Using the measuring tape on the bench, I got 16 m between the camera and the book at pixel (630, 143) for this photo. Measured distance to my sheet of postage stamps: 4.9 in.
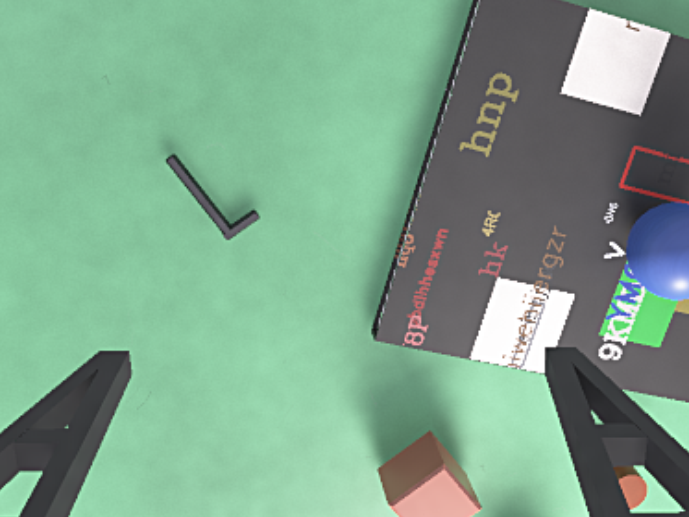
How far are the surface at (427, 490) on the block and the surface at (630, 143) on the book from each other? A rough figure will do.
7 in
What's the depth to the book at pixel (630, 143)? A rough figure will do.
I think there's been a mix-up: it looks like 16 in, not 16 m.
